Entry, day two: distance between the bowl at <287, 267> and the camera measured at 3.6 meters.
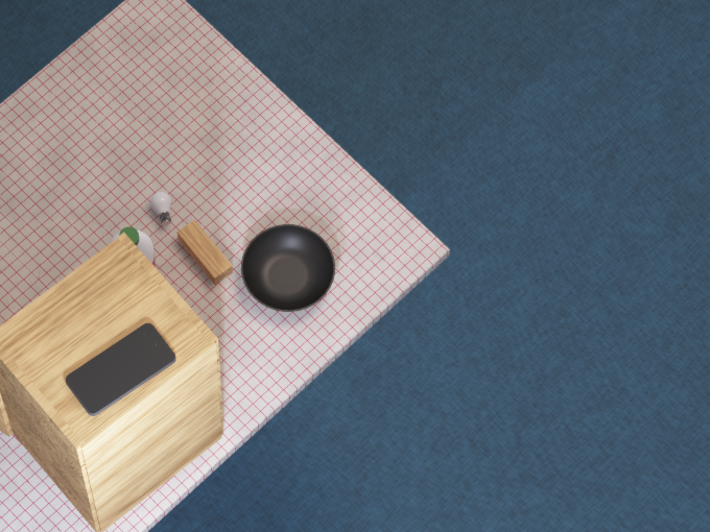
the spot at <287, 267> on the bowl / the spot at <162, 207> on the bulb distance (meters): 0.2
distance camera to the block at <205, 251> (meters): 3.6
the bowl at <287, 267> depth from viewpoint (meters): 3.6
